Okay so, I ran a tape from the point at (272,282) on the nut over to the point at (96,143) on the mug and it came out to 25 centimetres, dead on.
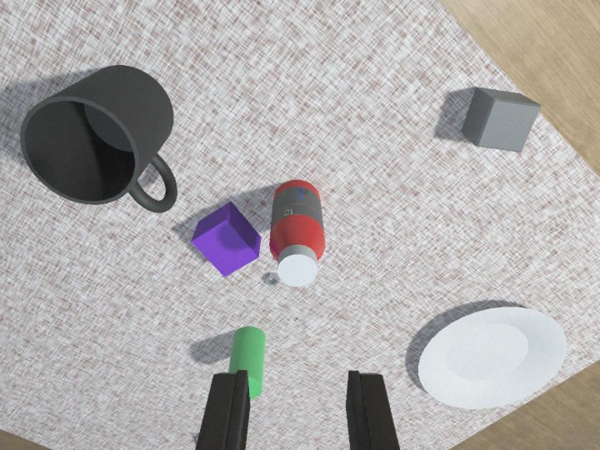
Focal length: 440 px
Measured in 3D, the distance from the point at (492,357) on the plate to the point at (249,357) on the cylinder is 34 centimetres.
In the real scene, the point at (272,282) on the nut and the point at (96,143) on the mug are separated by 25 centimetres, point to point.
